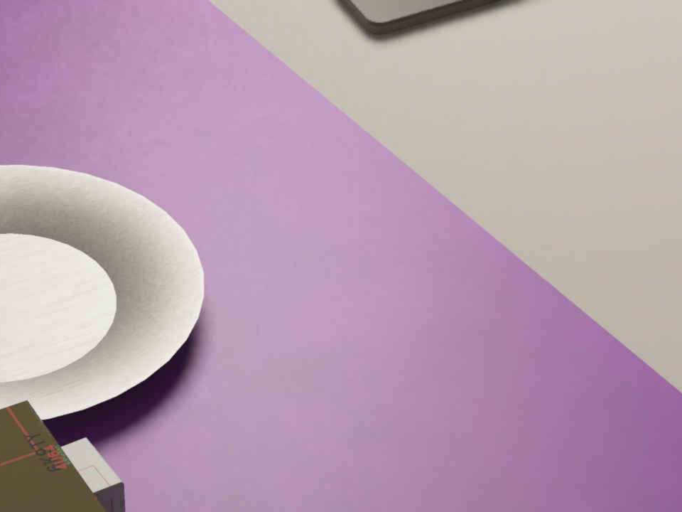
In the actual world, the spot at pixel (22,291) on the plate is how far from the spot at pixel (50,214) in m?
approximately 0.06 m

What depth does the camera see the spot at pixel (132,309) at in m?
approximately 1.85 m

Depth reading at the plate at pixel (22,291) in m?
approximately 1.87 m

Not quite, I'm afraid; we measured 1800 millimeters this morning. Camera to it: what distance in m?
1.8 m

